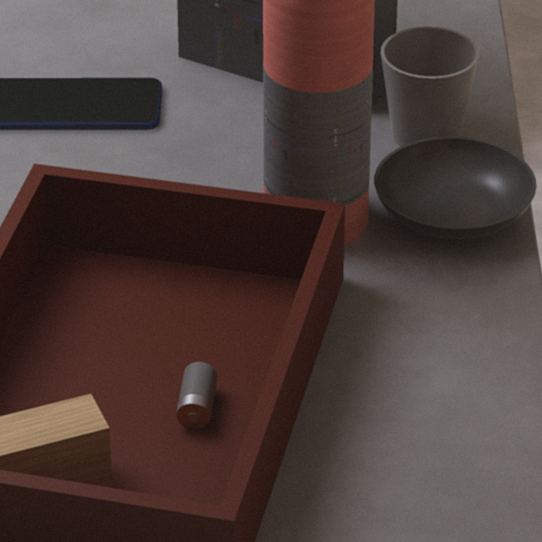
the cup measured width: 0.08m.
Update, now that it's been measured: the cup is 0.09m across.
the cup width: 0.09m.
